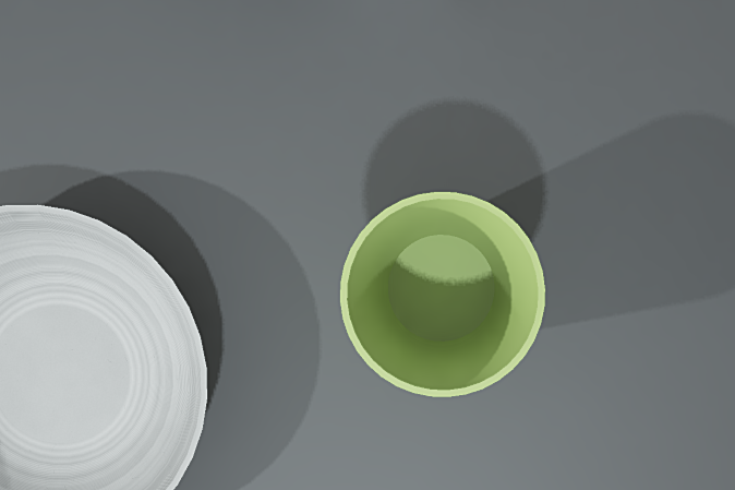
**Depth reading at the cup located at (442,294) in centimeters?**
59.7 centimeters

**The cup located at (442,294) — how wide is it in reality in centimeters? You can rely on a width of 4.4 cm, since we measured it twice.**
4.4 centimeters

